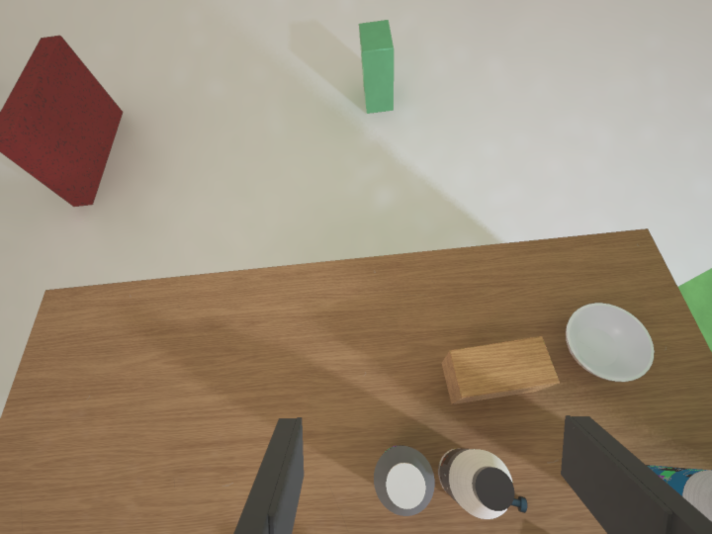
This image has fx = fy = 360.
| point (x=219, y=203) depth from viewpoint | 56.9 inches |
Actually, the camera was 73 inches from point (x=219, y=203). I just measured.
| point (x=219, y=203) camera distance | 73 inches |
